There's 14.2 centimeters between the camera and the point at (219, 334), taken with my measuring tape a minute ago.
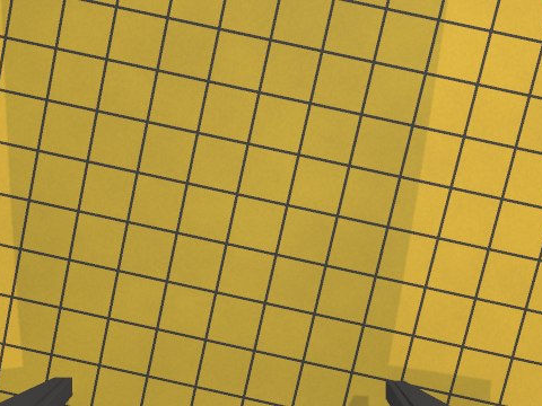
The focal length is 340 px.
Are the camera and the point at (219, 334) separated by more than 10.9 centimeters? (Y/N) Y
